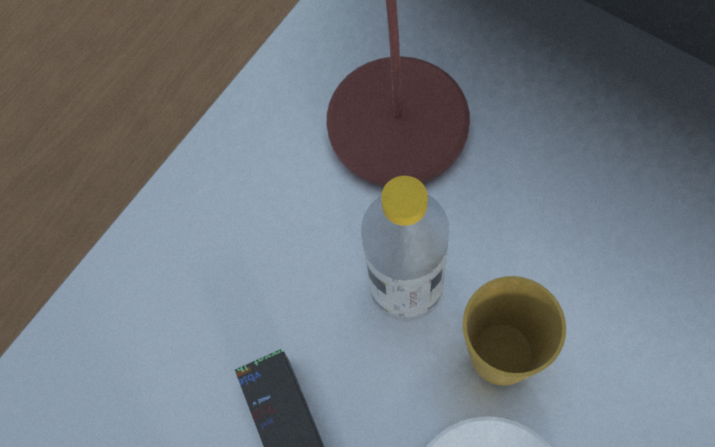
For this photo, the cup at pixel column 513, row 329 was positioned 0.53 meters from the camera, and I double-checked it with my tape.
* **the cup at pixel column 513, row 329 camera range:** 0.53 meters.
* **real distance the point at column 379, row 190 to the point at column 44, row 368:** 0.237 meters.
